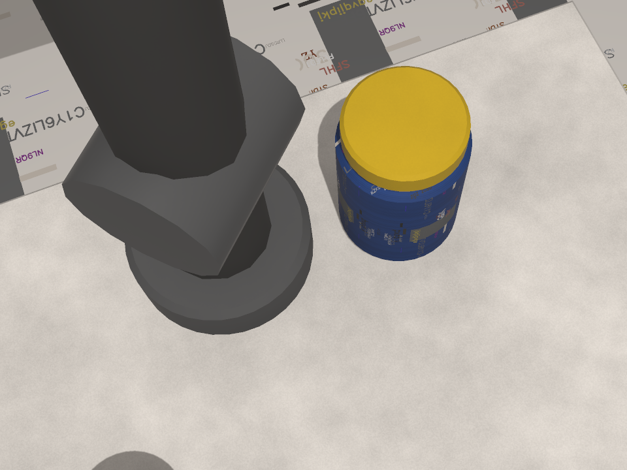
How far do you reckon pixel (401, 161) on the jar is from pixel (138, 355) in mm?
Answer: About 185mm apart.
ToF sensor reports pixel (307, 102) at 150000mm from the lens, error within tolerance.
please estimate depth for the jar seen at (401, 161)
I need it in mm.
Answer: Roughly 418mm.
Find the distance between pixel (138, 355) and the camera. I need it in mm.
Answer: The depth is 499mm.
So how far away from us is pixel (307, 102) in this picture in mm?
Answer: Roughly 552mm. The 150000mm figure must have the wrong number or unit.
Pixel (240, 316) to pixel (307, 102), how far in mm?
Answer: I'd say 148mm.
